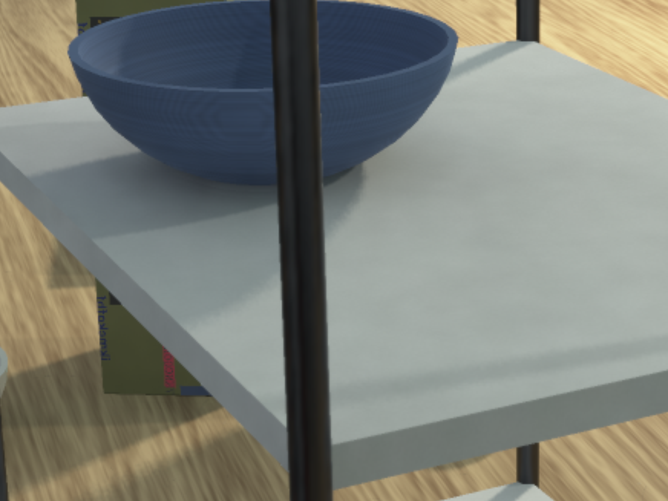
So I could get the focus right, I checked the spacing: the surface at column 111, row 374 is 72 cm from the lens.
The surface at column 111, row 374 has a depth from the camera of 72 cm.
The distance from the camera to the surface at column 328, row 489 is 33 cm.
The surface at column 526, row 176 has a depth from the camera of 46 cm.
